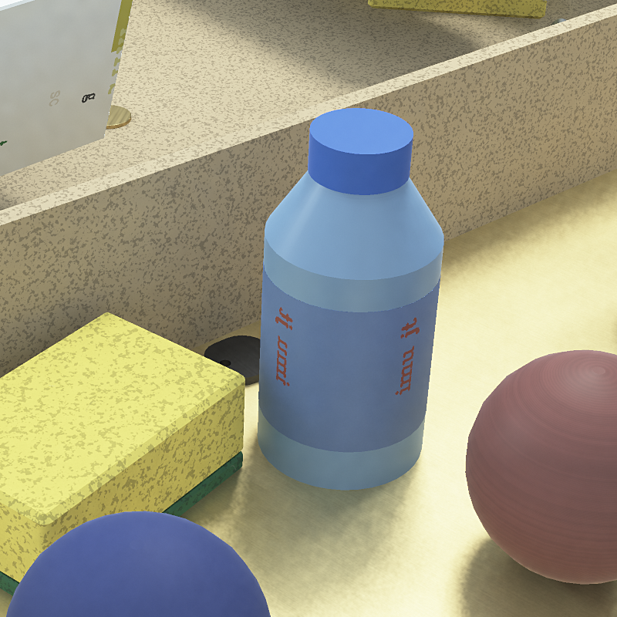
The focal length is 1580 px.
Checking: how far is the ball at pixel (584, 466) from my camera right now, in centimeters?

42 cm

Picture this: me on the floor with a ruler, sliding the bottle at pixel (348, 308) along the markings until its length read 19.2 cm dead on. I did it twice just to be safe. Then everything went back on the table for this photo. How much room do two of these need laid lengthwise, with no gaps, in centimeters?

38.4 cm

